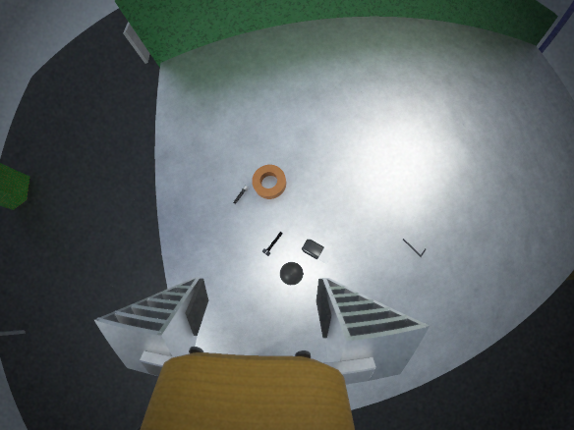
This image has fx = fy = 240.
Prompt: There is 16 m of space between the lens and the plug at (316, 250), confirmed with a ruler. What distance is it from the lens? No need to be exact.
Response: Roughly 16 inches. The 16 m figure must have the wrong number or unit.

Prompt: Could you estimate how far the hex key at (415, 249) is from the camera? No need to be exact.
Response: 16 inches.

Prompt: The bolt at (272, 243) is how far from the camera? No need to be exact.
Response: 16 inches.

